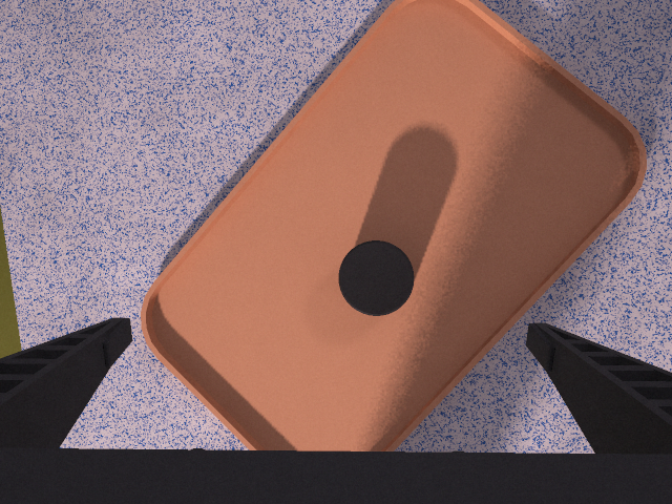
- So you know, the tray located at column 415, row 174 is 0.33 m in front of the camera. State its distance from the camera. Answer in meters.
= 0.33
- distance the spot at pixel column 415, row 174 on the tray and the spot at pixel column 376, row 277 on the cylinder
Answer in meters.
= 0.079
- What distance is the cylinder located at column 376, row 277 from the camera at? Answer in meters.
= 0.296
